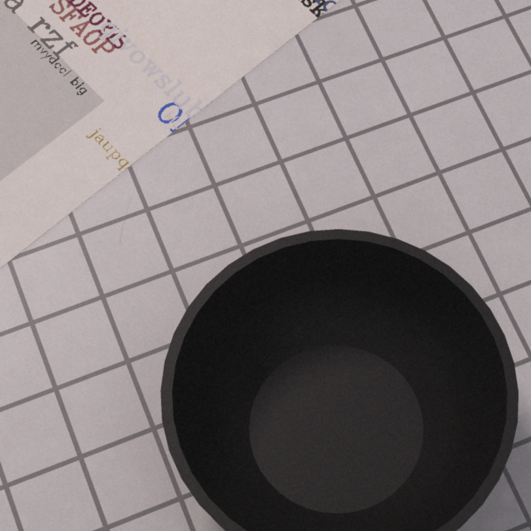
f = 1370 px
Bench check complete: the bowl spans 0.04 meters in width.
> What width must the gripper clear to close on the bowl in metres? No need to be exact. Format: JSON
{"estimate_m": 0.04}
